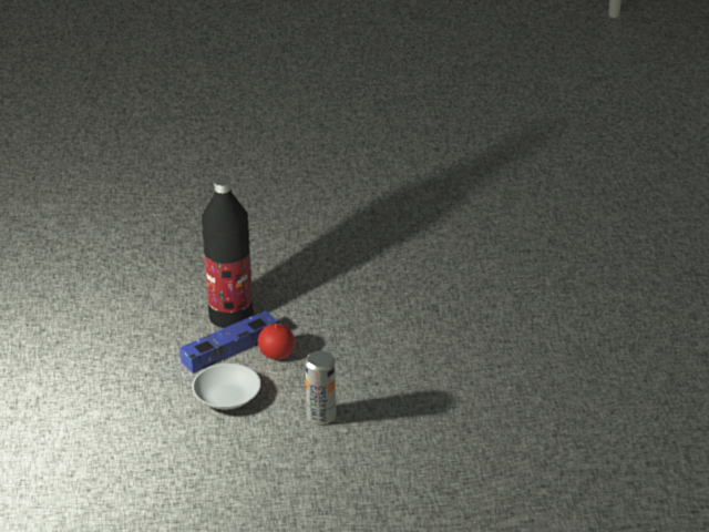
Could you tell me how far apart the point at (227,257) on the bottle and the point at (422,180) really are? 0.67 m
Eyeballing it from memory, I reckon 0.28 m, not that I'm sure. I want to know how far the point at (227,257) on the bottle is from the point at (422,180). 0.67 m
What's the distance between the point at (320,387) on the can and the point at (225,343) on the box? 0.28 m
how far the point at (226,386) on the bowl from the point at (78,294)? 0.43 m
